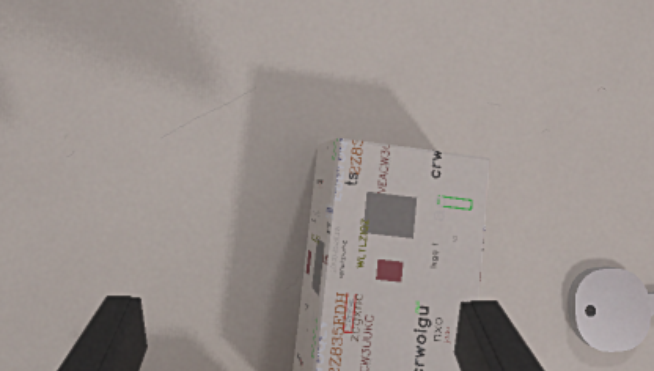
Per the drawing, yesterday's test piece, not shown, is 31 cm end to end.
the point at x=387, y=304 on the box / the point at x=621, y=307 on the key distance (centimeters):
9.5
